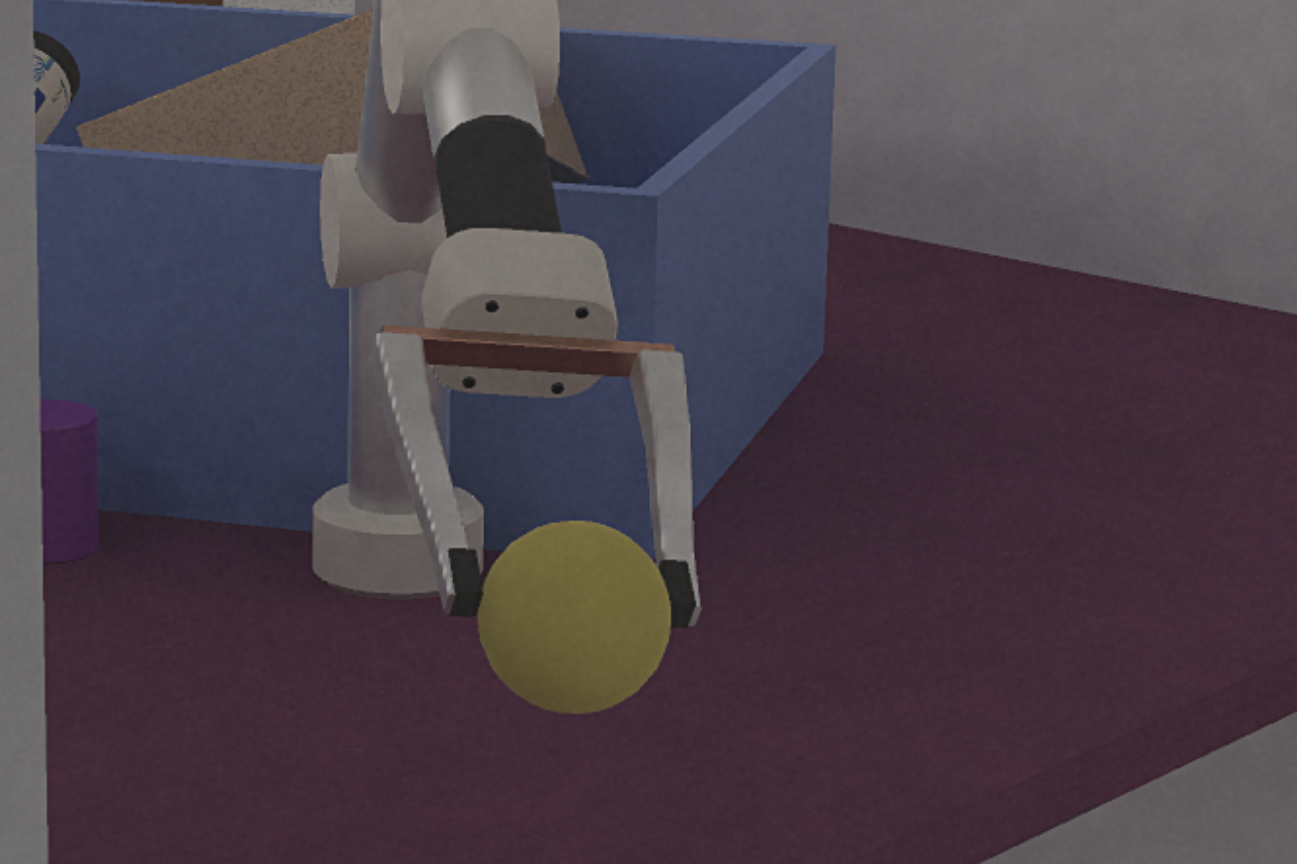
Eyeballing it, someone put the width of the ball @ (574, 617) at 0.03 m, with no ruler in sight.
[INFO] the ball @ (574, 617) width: 0.06 m
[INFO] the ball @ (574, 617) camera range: 1.29 m
